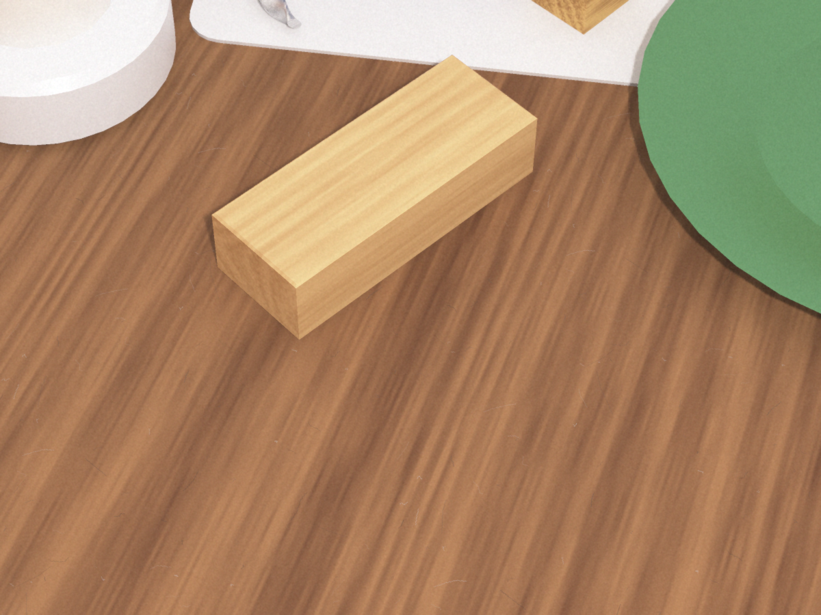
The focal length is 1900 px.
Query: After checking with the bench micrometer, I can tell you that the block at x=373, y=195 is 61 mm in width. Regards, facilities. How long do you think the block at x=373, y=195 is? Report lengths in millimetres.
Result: approx. 140 mm
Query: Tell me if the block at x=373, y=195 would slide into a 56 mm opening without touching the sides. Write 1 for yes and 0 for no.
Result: 0
